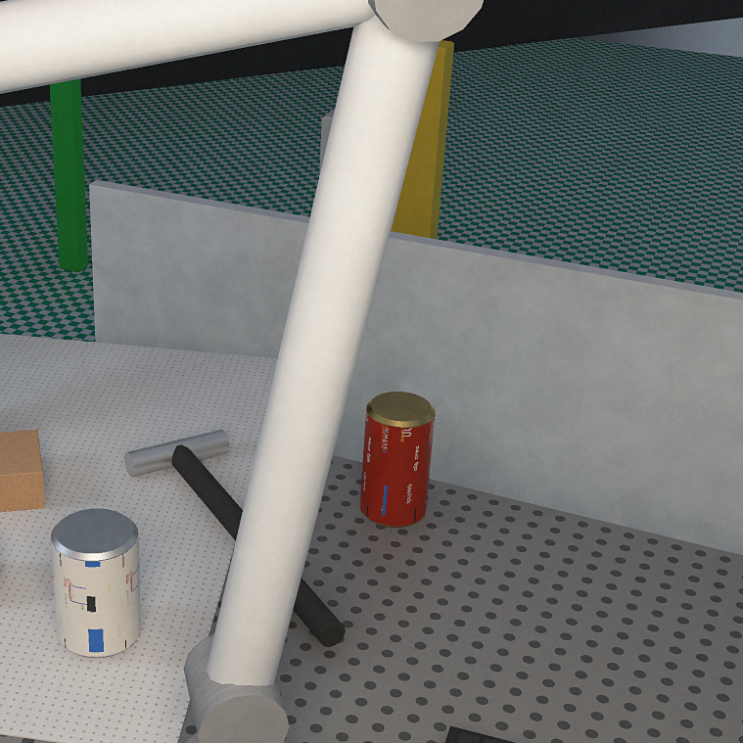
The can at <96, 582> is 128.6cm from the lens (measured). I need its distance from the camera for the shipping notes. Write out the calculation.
Depth = 128.6 cm (from the question)
No estimate is needed, so the answer is 128.6 cm.
